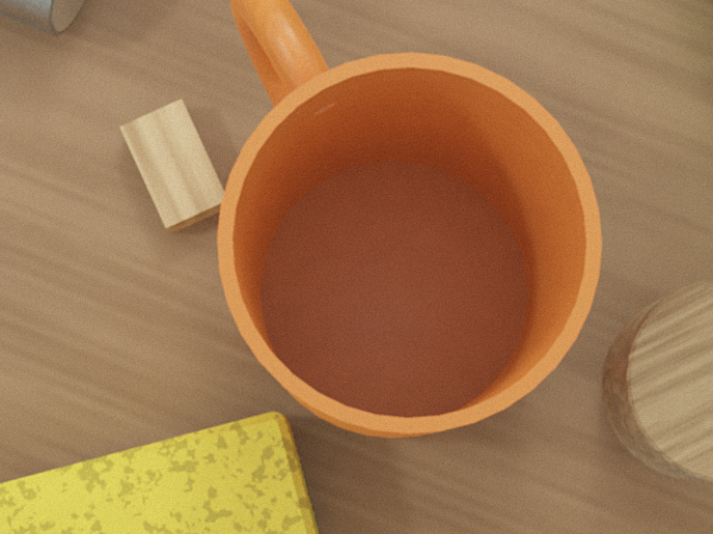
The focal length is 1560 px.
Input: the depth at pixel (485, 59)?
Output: 0.417 metres
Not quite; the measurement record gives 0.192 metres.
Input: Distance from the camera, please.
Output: 0.192 metres
